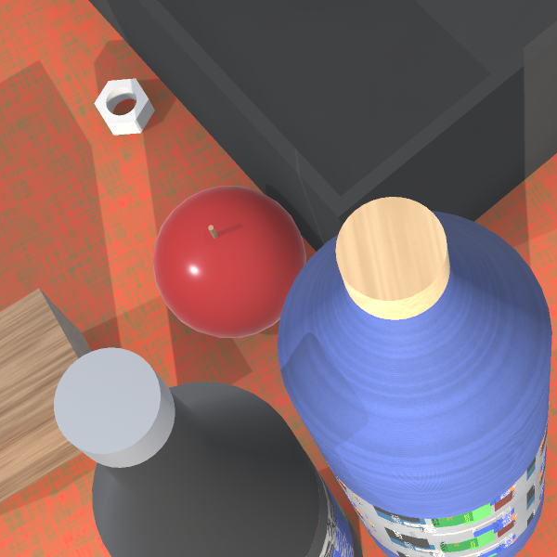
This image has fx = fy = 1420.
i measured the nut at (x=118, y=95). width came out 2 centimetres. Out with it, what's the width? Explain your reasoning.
Physical size: about 2.0 cm (as stated)
Answer: 2.0 cm
